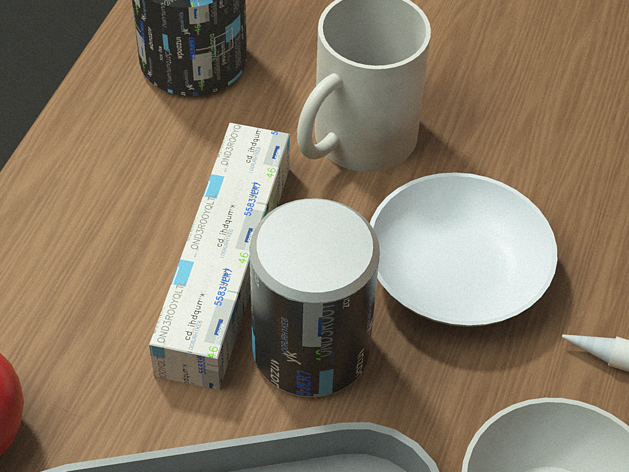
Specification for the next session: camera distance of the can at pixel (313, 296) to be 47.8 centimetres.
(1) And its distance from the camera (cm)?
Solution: 71.4 centimetres
